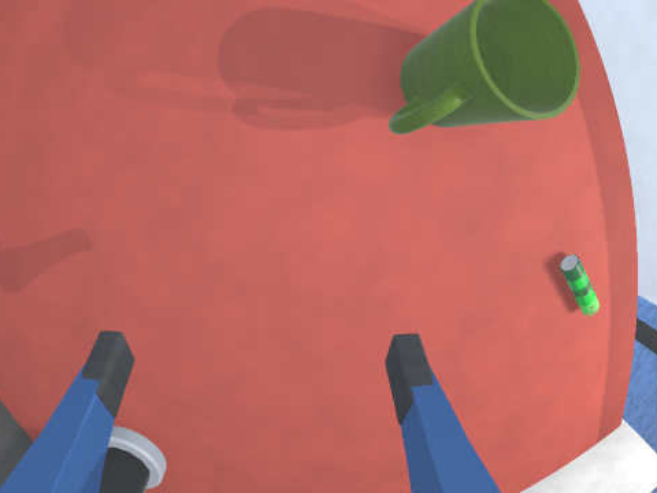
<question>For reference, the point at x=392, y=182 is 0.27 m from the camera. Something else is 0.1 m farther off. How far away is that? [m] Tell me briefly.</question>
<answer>It works out to 0.37 m.</answer>
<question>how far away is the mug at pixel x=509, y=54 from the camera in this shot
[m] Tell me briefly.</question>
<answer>0.198 m.</answer>
